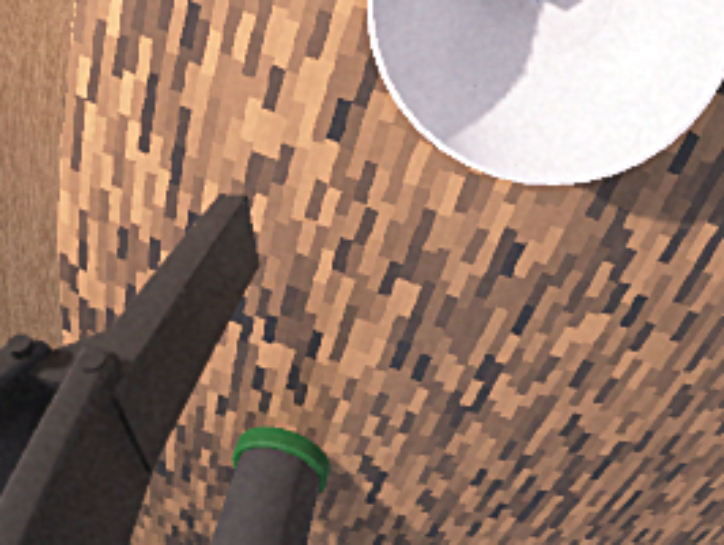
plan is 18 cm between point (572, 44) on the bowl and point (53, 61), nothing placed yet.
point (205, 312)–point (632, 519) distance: 61.3 cm
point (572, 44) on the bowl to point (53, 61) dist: 127.8 cm
